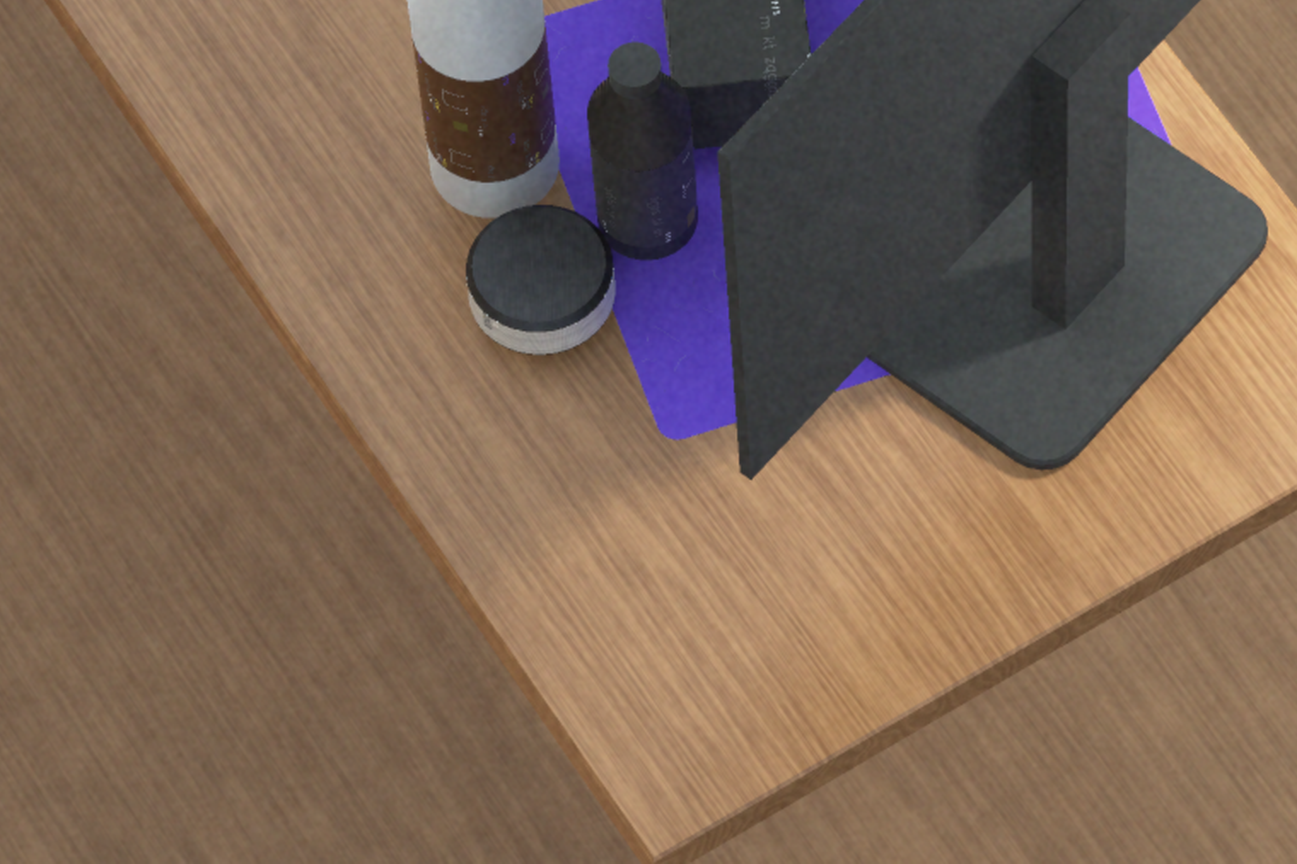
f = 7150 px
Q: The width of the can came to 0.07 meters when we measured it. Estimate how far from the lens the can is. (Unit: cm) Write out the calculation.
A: True span = 7.0 cm (as stated)
Endpoints: (466, 280), (613, 280)
Span in the image = 613 - 466 = 147 px
Distance from the camera = focal length * true span / span in the image = 7150 * 7.0 / 147 = 340.5 cm
